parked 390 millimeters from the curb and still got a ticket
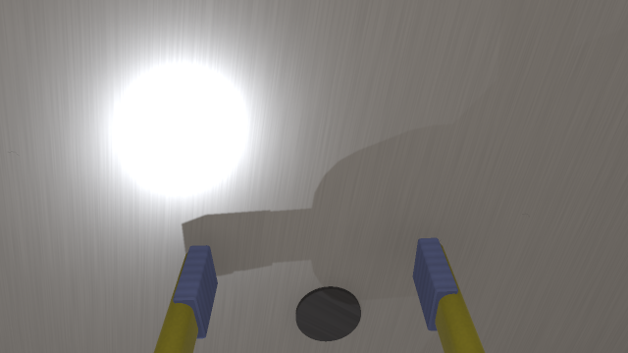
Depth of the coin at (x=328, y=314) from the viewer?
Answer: roughly 150 millimeters
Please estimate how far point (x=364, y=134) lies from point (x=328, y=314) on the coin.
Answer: roughly 66 millimeters
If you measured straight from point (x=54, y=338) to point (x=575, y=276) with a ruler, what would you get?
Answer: roughly 186 millimeters
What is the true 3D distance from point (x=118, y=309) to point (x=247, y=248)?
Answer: roughly 50 millimeters
